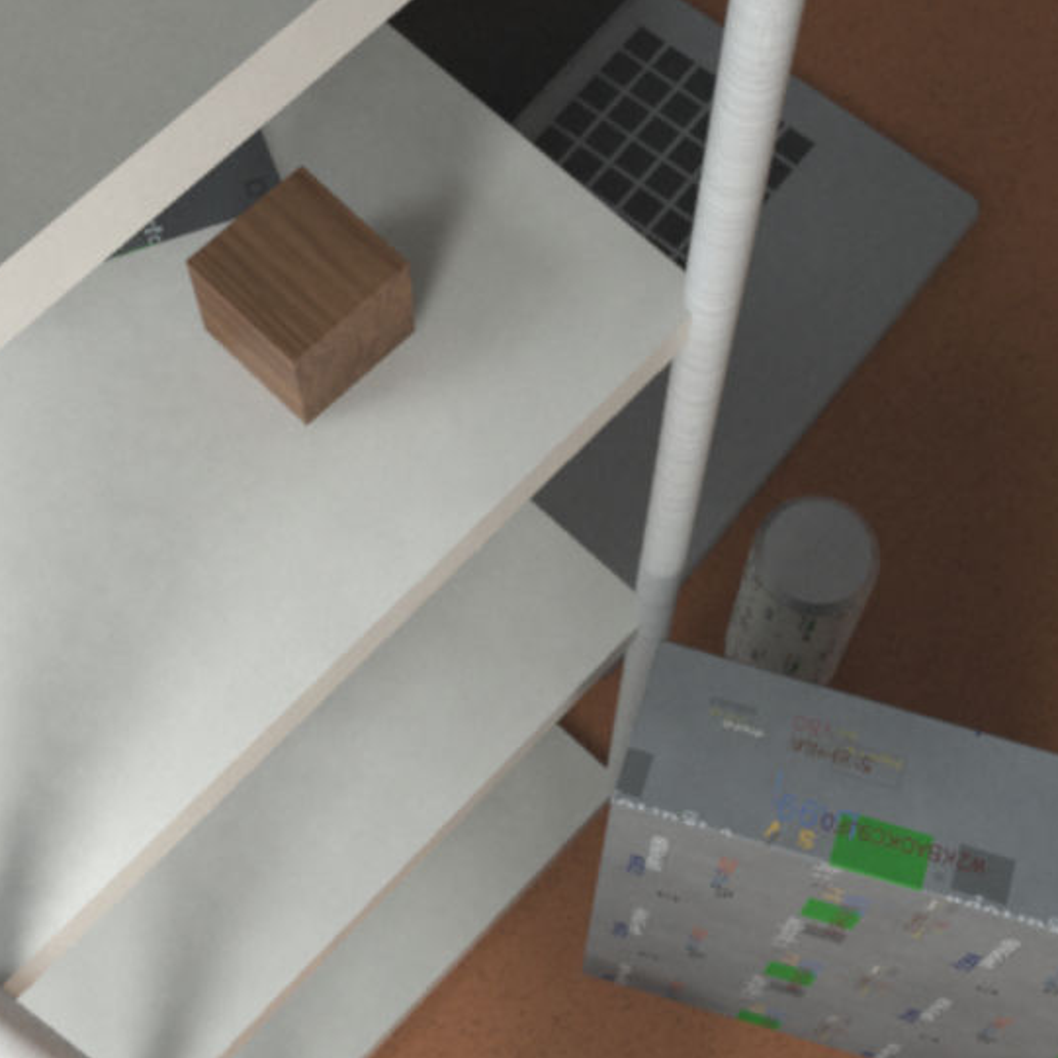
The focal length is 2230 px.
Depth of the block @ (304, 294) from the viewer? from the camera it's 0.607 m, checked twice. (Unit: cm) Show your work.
Depth: about 60.7 cm (as stated)
There's nothing to calculate: the depth is 60.7 cm.
